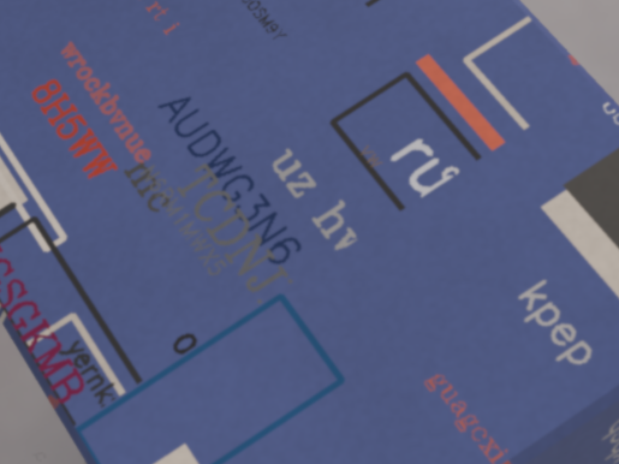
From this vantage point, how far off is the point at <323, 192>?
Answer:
6 in
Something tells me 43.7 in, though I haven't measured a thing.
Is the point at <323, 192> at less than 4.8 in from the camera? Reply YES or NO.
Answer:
NO
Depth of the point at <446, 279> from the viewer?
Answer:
5.7 in
